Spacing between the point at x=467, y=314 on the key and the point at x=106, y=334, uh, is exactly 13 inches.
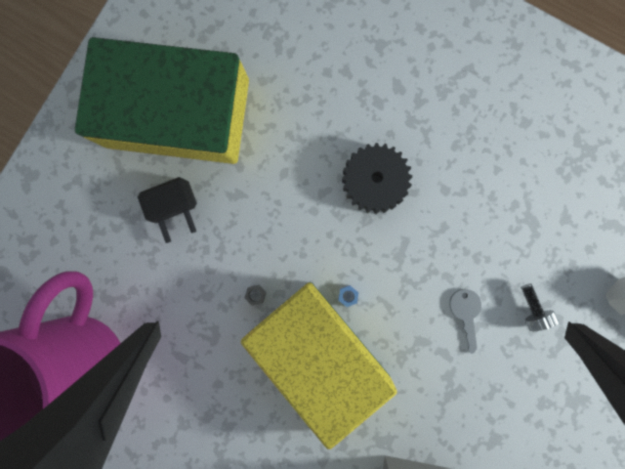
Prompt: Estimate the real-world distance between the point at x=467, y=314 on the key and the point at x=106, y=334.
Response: 13 inches

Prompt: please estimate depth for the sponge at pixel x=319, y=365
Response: ~15.2 inches

